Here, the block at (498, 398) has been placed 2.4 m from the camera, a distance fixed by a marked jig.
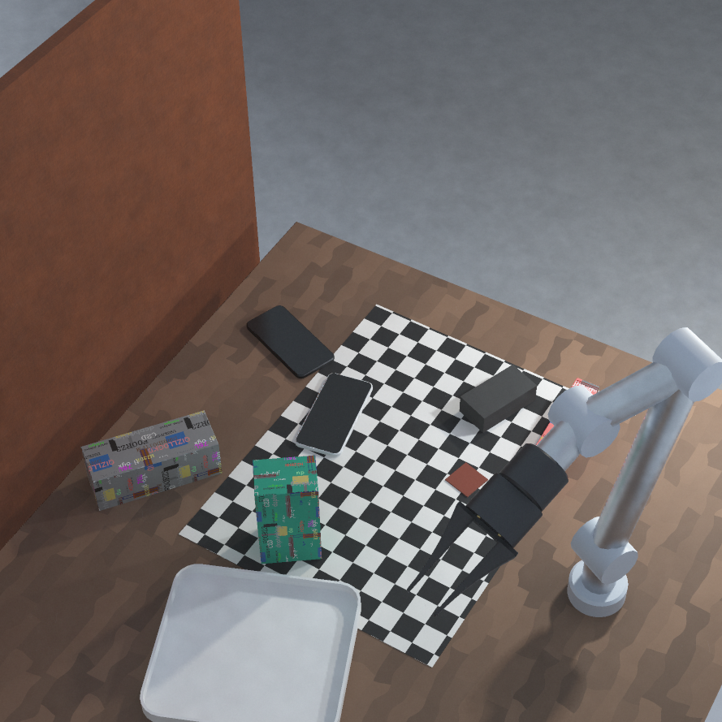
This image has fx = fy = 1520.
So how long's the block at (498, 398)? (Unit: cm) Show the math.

Depth ~ 240.0 cm (as stated)
Edge pixels: (467, 417), (528, 378)
Span in pixels = sqrt((528 - 467)**2 + (417 - 378)**2) = 72 px
Actual span = depth * span in pixels / focal length = 240.0 * 72 / 1520 = 11.4 cm
